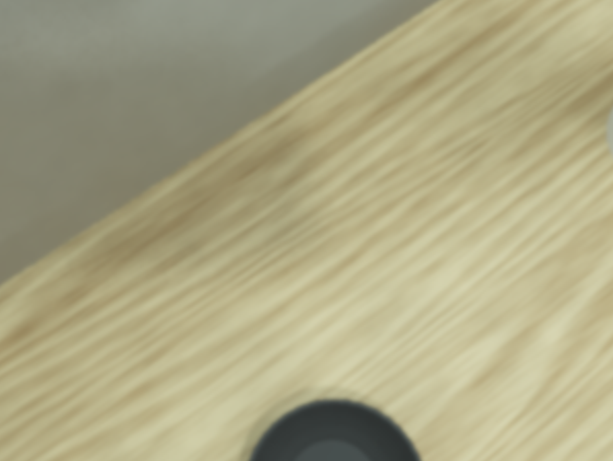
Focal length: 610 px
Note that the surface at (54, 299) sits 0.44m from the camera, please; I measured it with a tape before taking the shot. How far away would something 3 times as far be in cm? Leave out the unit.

132

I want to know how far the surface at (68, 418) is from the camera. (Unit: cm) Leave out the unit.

41.5

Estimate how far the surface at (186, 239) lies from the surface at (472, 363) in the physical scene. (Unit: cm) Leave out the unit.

22.6

